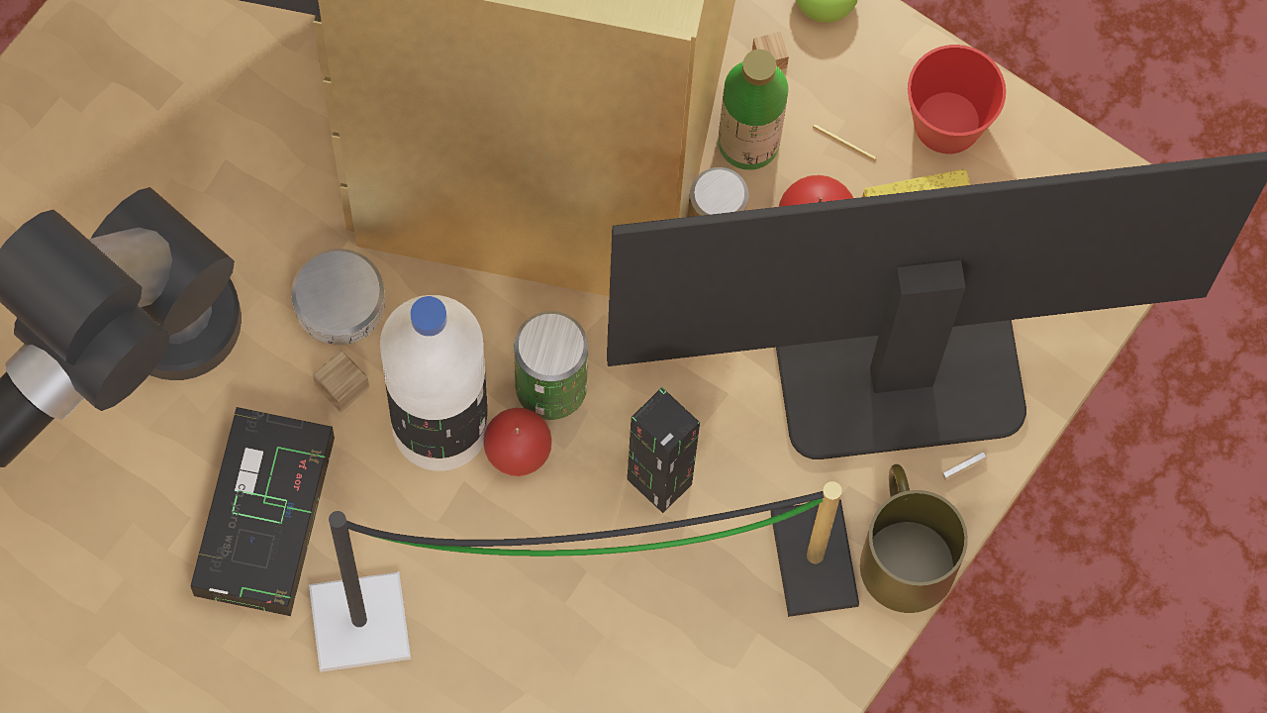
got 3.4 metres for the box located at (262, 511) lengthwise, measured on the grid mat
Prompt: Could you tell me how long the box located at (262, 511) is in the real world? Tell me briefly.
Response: 3.4 metres can't be right. It looks like about 0.18 metres.

